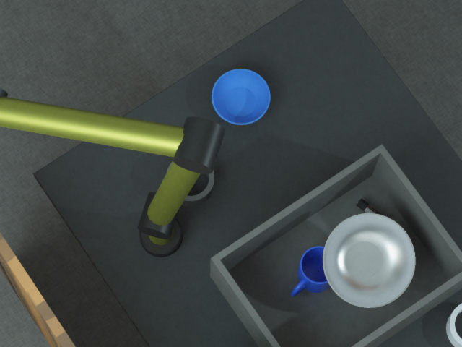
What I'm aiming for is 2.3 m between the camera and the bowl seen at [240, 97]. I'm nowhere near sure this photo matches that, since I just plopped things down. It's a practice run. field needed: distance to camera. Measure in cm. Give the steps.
Physical size ≈ 11.7 cm
Opposite edges: (220, 76), (261, 117)
Size in the image = √((261 - 220)² + (117 - 76)²) = 58 px
Focal length ≈ 1710 px
Depth = focal length · physical size / size in the image = 1710 · 11.7 / 58 = 344.9 cm
